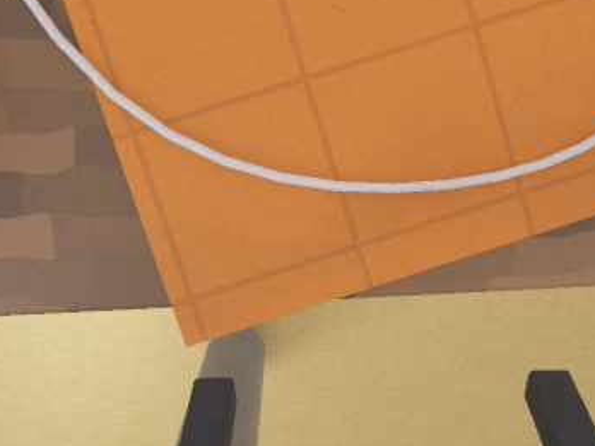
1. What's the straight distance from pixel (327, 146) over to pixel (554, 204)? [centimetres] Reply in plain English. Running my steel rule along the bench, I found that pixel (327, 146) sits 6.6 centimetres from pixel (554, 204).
It's 6.6 centimetres.
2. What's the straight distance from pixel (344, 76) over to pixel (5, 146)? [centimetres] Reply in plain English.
9.2 centimetres
